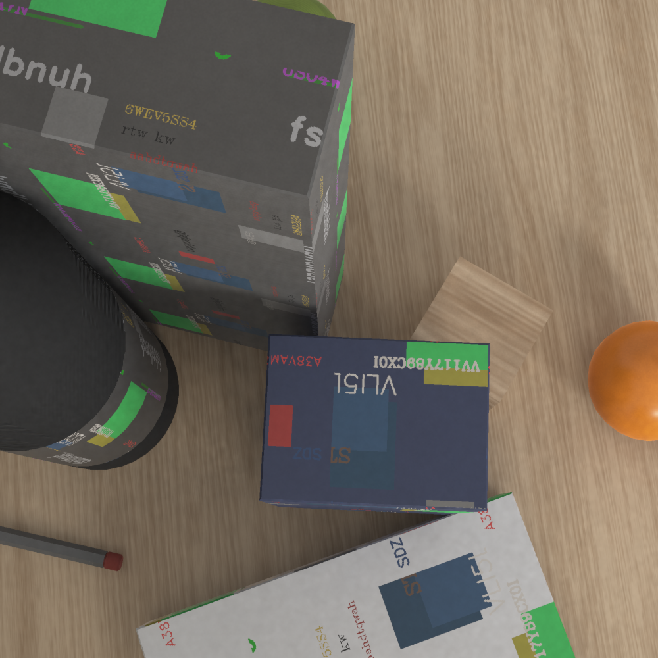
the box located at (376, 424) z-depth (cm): 41.8
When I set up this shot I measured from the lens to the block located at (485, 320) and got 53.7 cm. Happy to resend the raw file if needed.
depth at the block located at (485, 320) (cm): 53.7
